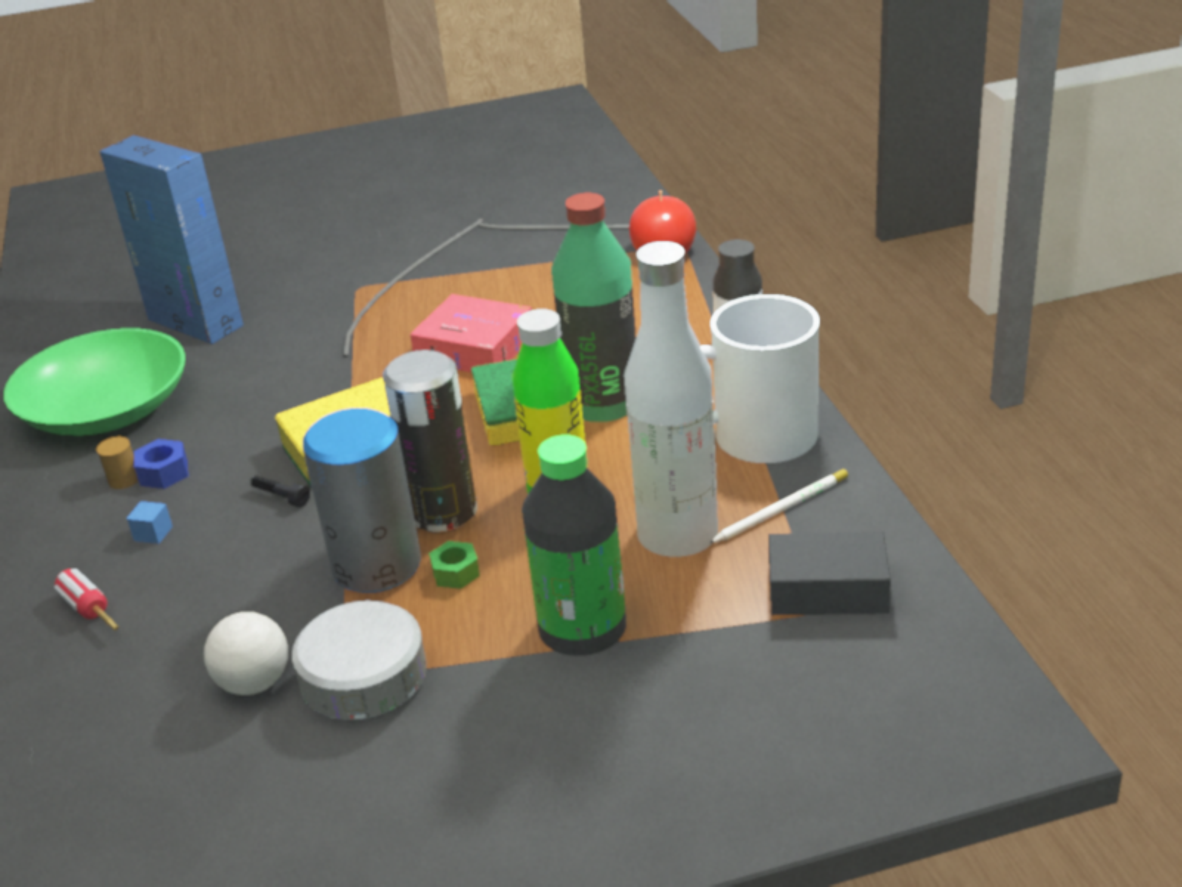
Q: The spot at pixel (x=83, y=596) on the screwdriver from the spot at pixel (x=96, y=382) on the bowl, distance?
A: 33.5 centimetres.
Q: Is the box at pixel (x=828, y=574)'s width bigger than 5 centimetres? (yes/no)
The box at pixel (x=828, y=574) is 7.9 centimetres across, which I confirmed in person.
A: Yes.
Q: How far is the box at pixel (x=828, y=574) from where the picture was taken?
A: 100 centimetres.
